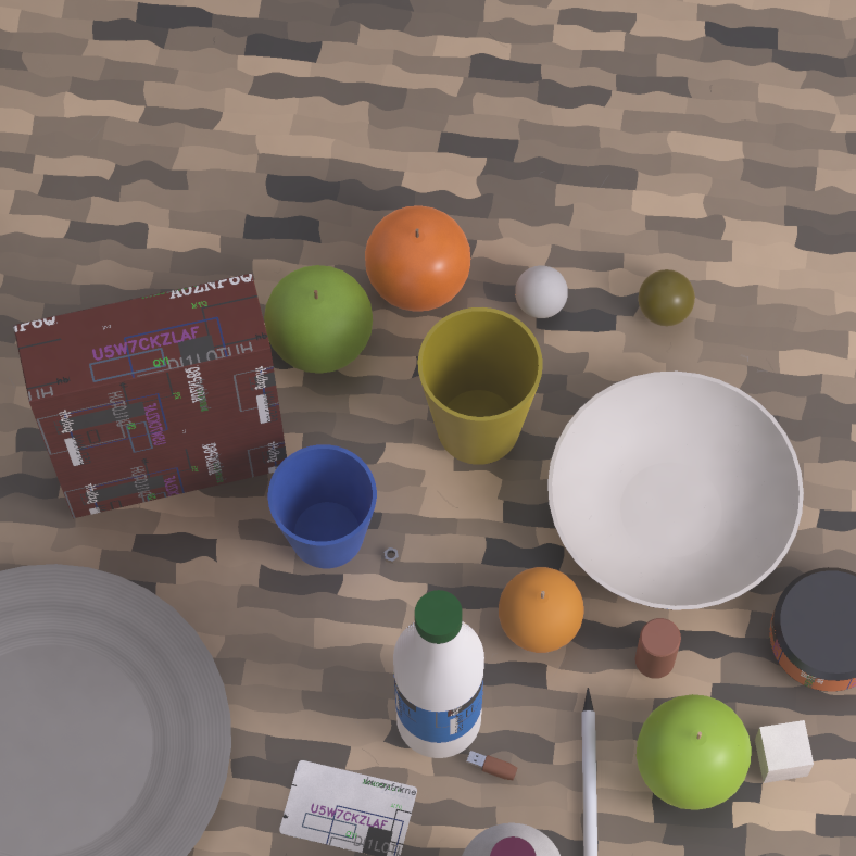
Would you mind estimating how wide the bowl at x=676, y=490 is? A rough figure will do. 0.2 meters
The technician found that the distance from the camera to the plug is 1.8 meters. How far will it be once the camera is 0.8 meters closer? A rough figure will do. 1 meter
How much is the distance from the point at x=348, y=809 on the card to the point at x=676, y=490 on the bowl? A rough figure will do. 0.3 meters
